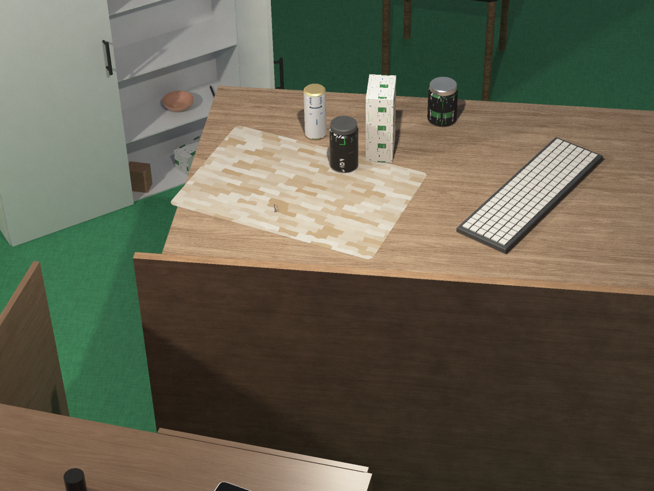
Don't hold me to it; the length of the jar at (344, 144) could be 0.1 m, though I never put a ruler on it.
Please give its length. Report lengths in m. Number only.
0.13

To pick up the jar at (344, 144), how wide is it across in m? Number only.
0.07

